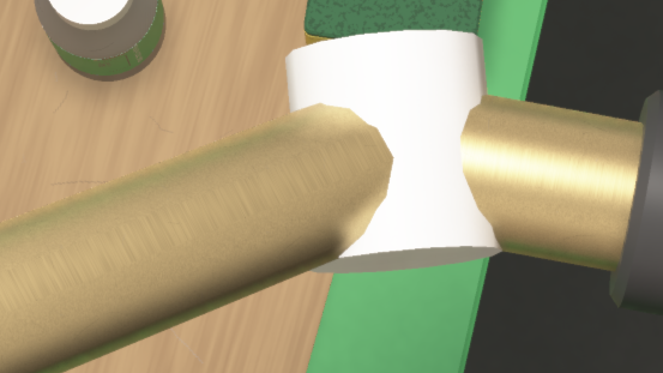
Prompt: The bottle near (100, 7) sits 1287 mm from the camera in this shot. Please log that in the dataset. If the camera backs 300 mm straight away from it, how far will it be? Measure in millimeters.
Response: 1587 mm

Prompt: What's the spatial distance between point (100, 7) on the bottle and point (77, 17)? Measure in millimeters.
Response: approximately 8 mm

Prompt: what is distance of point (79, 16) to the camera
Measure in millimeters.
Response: approximately 1287 mm

